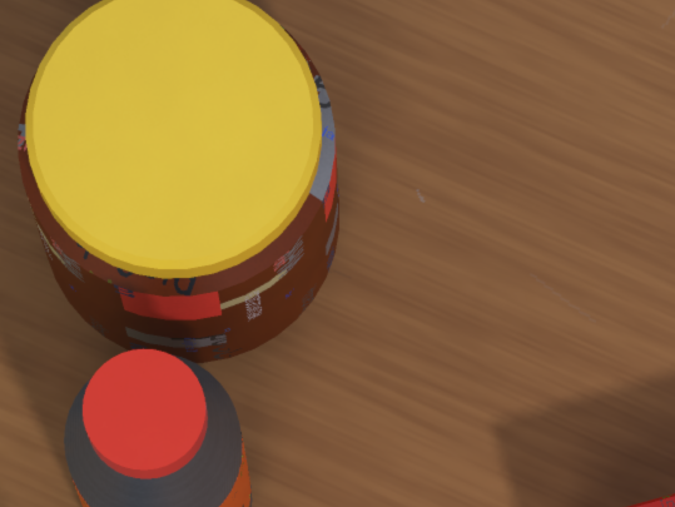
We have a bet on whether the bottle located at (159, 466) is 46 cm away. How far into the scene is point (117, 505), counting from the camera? 130 cm.
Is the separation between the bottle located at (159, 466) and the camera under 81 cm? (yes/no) no
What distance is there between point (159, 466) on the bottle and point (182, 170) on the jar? It comes to 8 cm.
